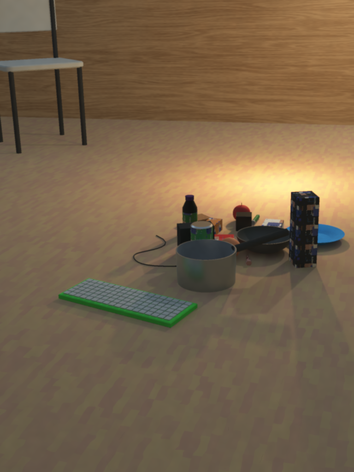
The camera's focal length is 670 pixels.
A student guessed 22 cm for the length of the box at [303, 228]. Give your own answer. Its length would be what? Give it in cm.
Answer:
~23 cm.
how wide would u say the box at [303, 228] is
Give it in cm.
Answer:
~8 cm.
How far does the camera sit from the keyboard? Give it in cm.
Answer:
~174 cm.
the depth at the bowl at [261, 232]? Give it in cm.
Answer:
~219 cm.
